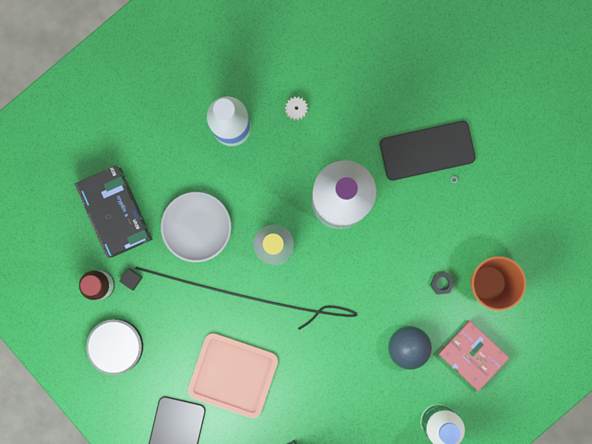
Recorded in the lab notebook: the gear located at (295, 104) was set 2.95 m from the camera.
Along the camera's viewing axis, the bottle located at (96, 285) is 2.82 m out.
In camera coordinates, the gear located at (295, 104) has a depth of 2.95 m.
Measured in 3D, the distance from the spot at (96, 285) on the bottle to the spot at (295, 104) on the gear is 0.57 m.
